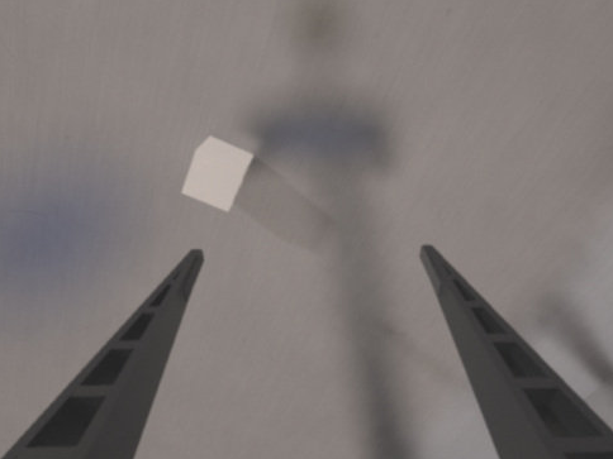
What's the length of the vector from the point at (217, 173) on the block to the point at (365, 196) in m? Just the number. 0.091
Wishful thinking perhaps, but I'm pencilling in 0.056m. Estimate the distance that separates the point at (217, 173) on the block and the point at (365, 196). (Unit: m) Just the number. 0.091
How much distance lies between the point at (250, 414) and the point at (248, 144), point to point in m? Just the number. 0.244
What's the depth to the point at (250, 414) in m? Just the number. 0.333
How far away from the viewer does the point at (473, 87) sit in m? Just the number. 0.193
